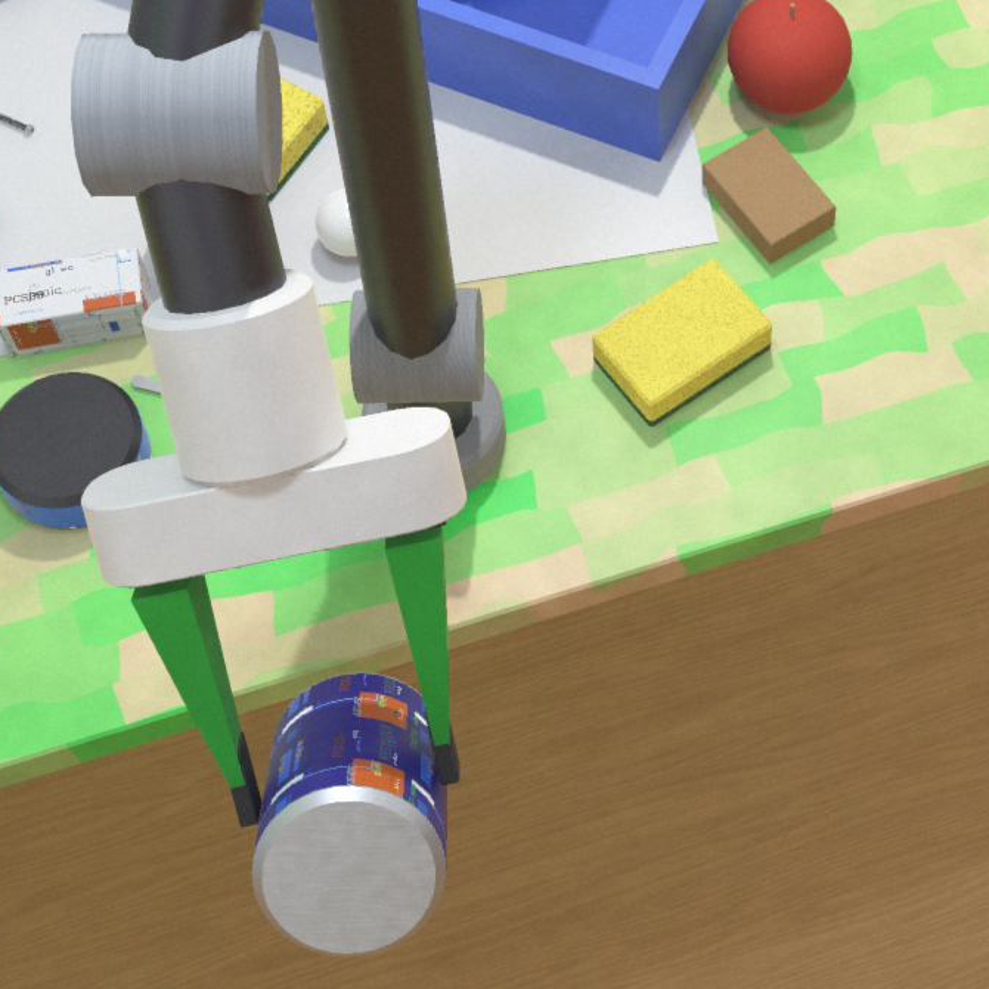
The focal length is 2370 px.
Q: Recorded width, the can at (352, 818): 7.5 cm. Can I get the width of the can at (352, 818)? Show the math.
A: Real size: about 7.5 cm (from the question)
Answer: 7.5 cm
